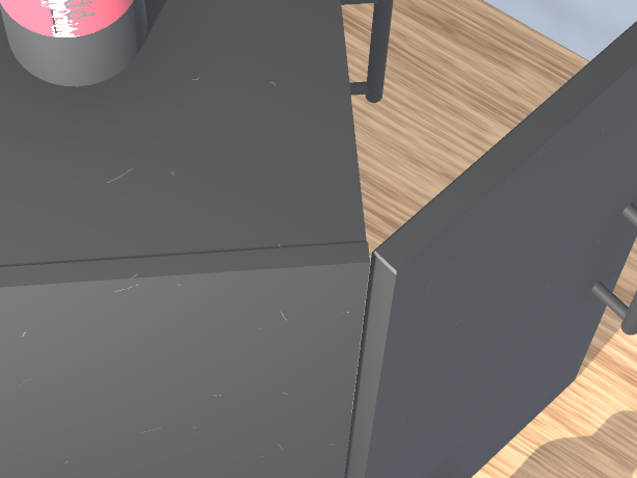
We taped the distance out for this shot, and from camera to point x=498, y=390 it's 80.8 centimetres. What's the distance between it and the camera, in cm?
80.8 centimetres

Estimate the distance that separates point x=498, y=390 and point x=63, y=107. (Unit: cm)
30.7 centimetres

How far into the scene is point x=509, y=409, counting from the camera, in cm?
86.7 centimetres

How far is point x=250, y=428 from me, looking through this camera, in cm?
67.5 centimetres

